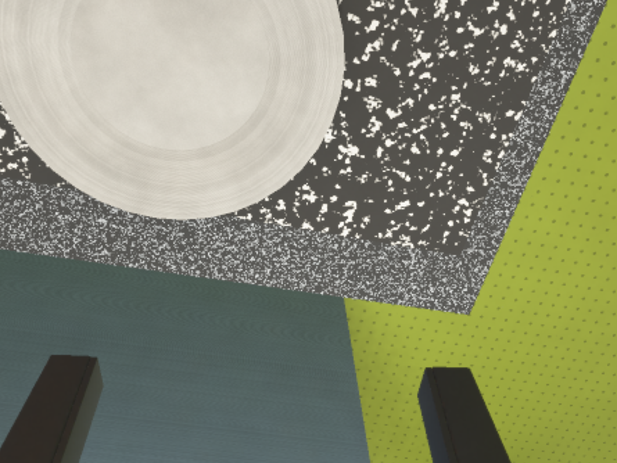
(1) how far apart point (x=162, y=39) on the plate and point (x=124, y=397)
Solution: about 547 millimetres
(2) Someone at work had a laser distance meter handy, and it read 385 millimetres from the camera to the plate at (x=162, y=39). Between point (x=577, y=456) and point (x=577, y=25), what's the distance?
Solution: about 1679 millimetres
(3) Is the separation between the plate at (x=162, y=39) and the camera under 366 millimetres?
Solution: no
